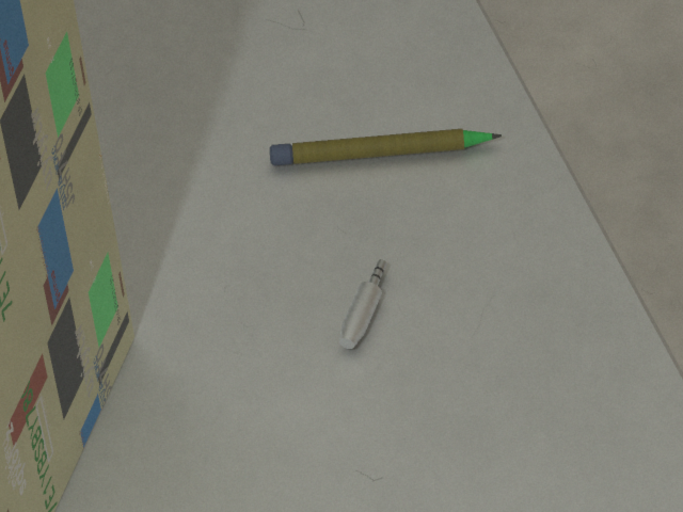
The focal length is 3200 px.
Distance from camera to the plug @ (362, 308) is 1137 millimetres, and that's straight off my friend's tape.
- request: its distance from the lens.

1137 millimetres

